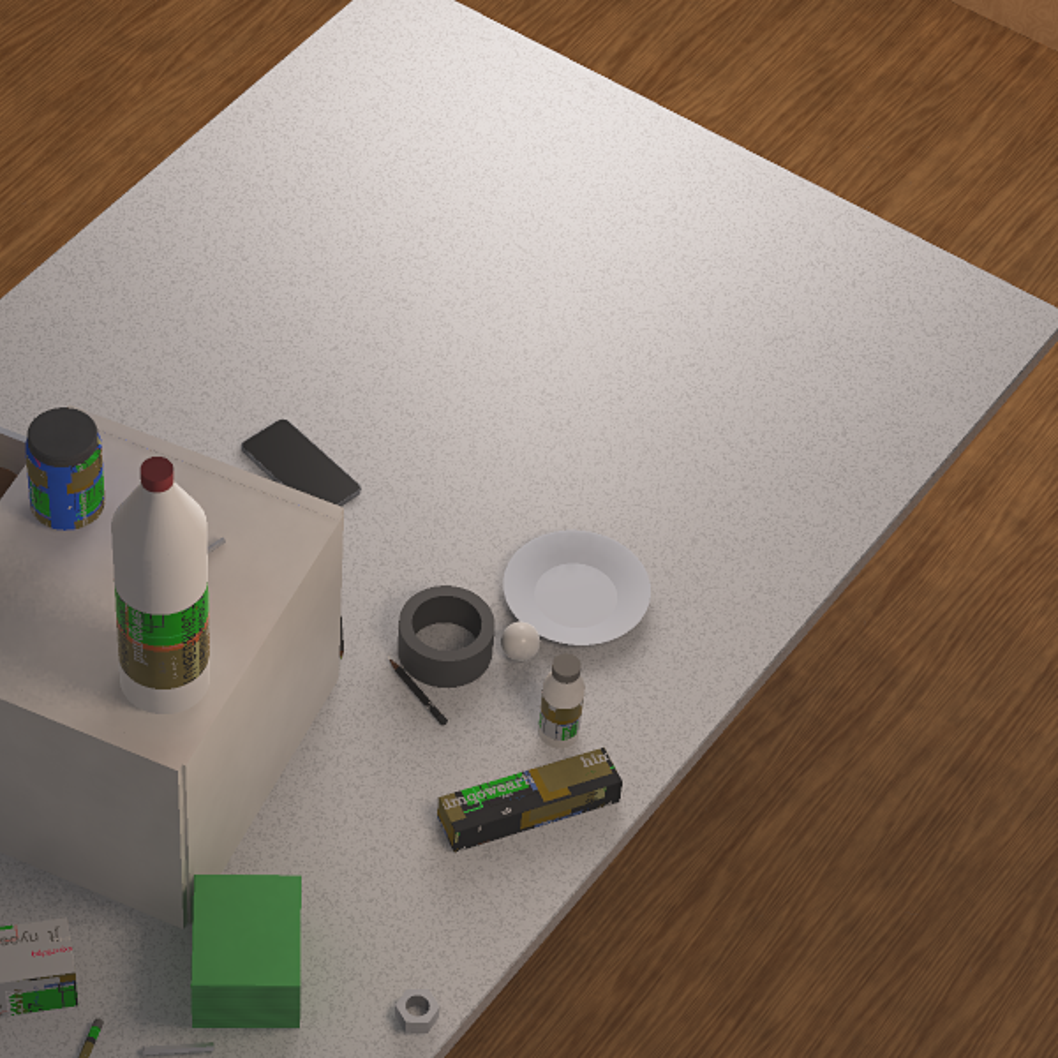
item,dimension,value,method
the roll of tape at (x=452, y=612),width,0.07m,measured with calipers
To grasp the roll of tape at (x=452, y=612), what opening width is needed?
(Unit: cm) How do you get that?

True size ≈ 7.0 cm, as given
There's nothing to calculate: the width is 7.0 cm.
